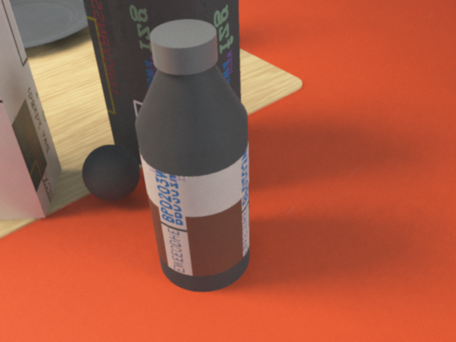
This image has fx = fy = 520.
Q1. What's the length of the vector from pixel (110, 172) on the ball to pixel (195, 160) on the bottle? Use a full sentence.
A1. The Euclidean distance from pixel (110, 172) on the ball to pixel (195, 160) on the bottle measures 11.7 cm.

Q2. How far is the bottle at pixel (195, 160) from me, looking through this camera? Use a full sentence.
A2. The distance between the lens and the bottle at pixel (195, 160) is 24.4 cm.

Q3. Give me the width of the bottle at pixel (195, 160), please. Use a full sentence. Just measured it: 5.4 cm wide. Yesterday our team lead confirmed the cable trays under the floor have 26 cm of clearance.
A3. The true width of the bottle at pixel (195, 160) is 5.4 cm.

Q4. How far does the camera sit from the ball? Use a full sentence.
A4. The depth of the ball is 34.2 cm.

